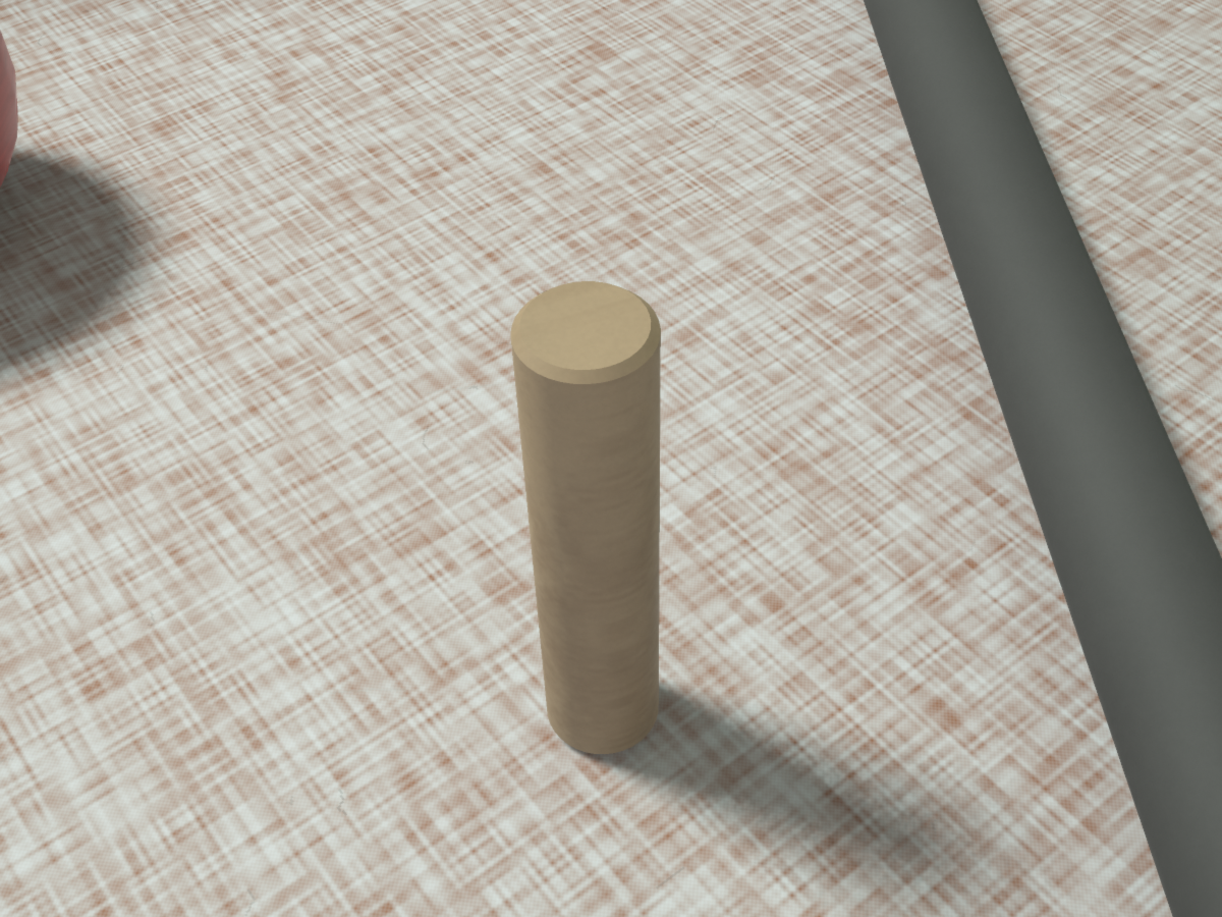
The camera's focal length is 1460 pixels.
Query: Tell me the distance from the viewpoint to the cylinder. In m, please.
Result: 0.187 m
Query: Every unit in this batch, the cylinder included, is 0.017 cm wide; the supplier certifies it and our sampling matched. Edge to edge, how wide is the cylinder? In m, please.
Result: About 0.017 m, going by the photo. Is 0.017 cm a typo?
